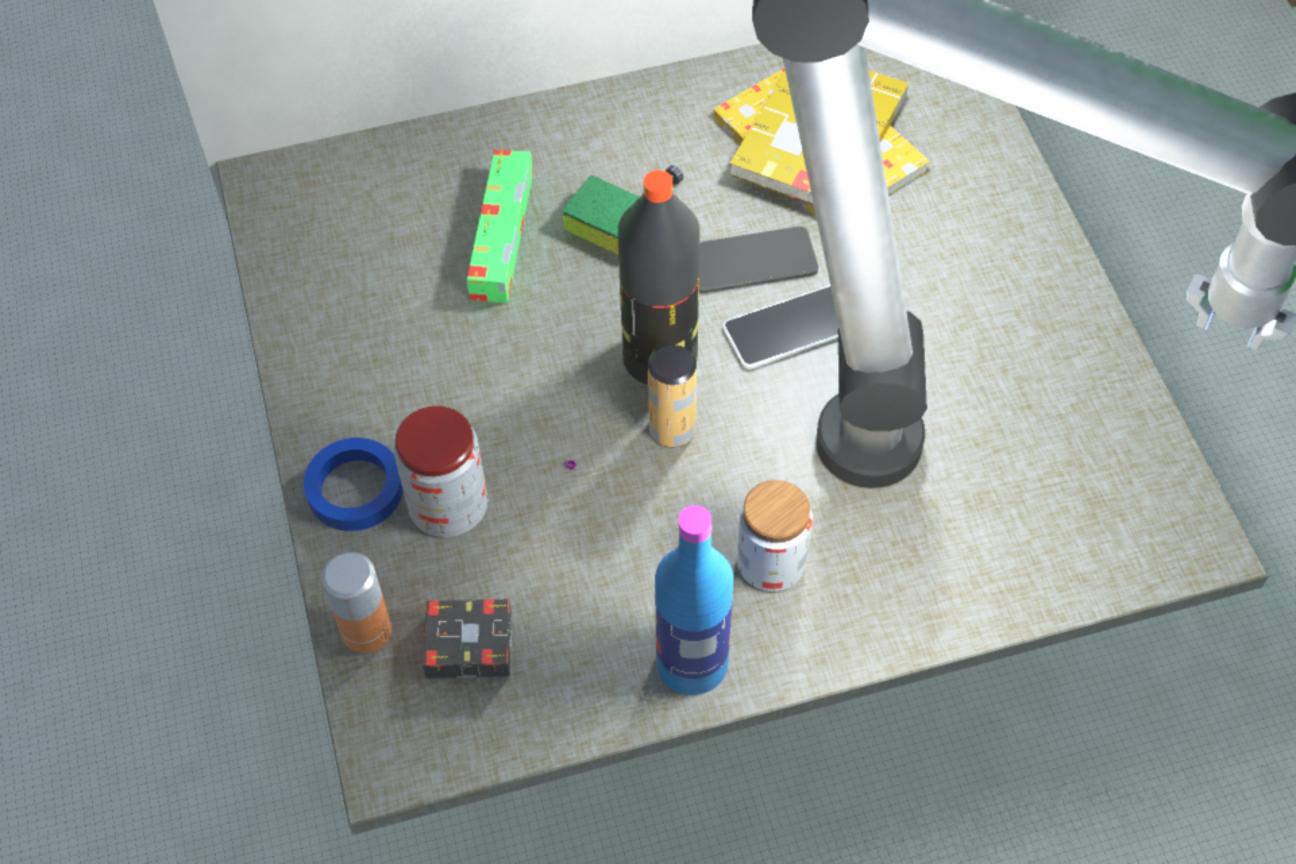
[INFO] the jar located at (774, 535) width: 0.07 metres
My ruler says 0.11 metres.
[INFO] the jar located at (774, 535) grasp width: 0.11 metres
